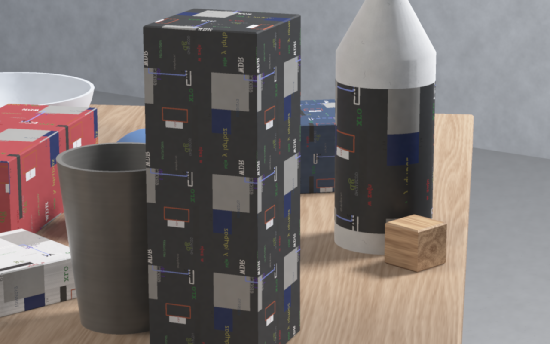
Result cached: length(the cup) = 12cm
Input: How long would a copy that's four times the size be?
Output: 48cm
